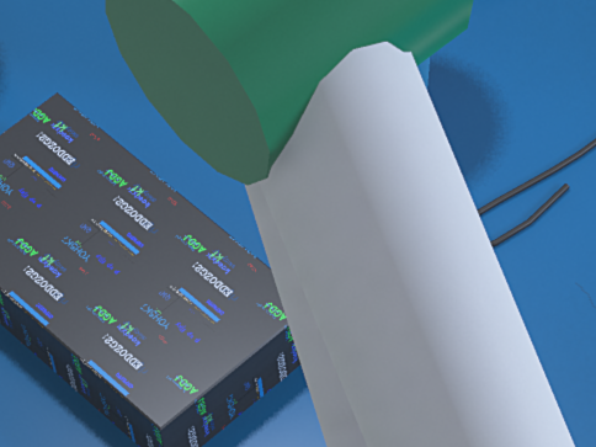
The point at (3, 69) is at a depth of 1545 mm.
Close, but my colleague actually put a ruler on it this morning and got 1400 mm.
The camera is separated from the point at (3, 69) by 1400 mm.
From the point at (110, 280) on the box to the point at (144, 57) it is 424 mm.
